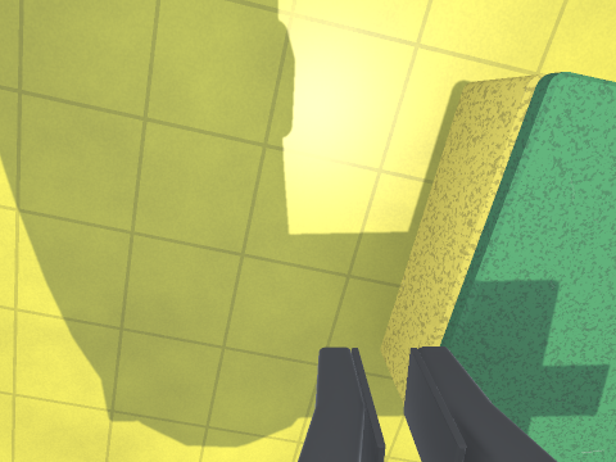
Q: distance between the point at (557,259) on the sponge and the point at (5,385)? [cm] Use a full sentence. Going straight from the point at (557,259) on the sponge to the point at (5,385) covers 18 cm.
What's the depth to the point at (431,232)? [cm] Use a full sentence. The distance between the lens and the point at (431,232) is 12 cm.
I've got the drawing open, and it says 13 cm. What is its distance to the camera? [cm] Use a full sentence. The point at (431,232) has a depth from the camera of 13 cm.
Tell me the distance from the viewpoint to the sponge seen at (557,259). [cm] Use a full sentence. The depth at the sponge seen at (557,259) is 10 cm.
